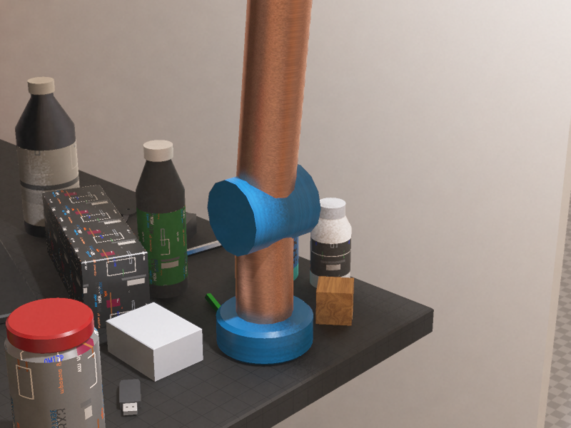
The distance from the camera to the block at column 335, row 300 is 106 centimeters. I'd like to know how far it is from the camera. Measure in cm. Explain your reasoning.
Depth: about 106.0 cm (your figure)
There's nothing to calculate: the depth is 106.0 cm.
